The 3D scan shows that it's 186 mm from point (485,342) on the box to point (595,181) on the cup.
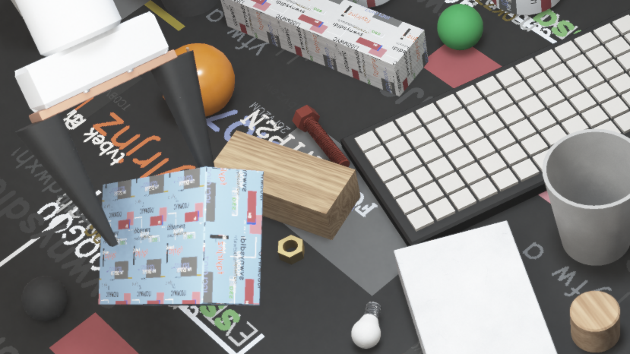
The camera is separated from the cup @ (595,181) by 1393 mm.
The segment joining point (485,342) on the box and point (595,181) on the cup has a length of 186 mm.
